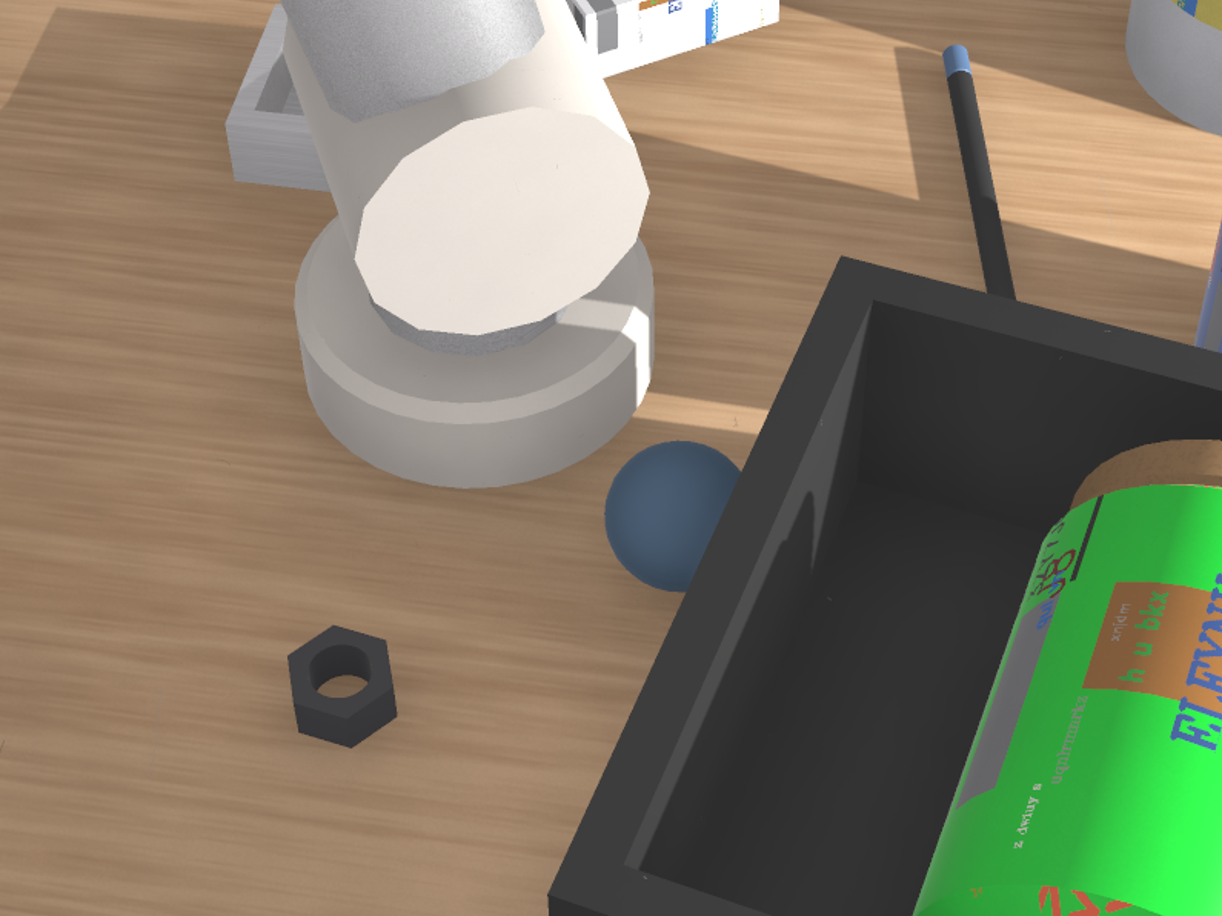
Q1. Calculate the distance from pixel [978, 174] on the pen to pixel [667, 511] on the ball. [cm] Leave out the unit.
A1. 18.2

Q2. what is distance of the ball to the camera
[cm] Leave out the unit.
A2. 65.1

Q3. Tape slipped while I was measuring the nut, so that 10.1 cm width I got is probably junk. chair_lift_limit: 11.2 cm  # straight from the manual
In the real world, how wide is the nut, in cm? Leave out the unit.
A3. 2.5

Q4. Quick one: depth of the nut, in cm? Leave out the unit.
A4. 65.9

